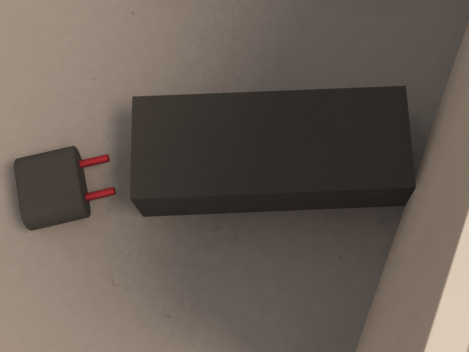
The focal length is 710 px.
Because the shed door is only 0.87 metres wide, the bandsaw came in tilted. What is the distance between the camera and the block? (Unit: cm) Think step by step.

True size ≈ 14.1 cm
Endpoints: (131, 156), (411, 145)
Size in the image = √((411 - 131)² + (156 - 145)²) = 280 px
Distance from the camera = focal length · true size / size in the image = 710 · 14.1 / 280 = 35.8 cm
